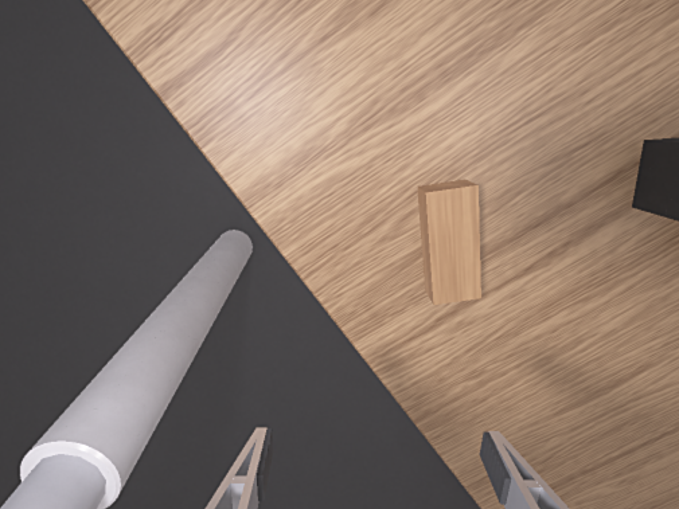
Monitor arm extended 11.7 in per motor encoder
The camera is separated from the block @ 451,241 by 11.4 in.
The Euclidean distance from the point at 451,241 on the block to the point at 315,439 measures 44.9 in.
